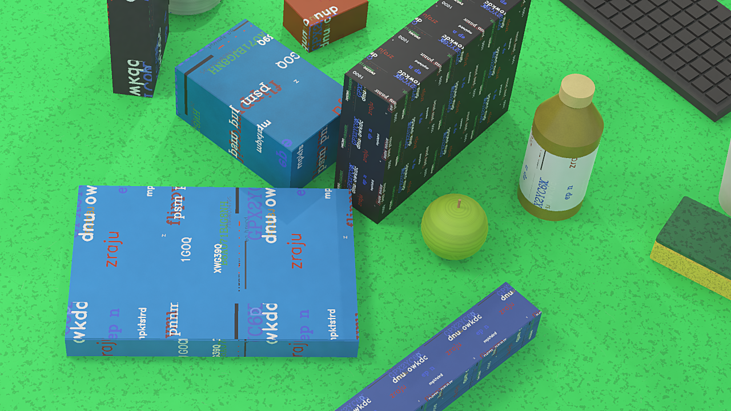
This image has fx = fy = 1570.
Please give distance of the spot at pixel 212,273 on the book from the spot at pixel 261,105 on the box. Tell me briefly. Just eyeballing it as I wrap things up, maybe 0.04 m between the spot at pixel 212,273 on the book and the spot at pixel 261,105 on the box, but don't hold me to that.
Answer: 0.17 m or so.
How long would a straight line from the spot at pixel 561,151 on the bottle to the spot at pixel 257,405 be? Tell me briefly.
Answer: Looks like 0.35 m.
